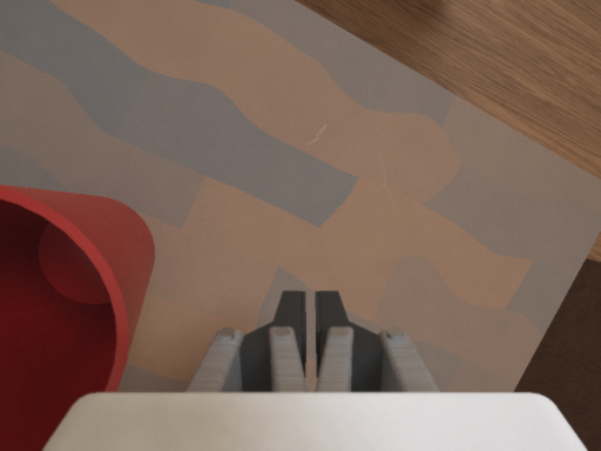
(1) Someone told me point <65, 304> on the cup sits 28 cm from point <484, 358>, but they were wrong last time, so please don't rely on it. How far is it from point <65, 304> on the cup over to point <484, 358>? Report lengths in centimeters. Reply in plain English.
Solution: Looks like 22.7 cm.
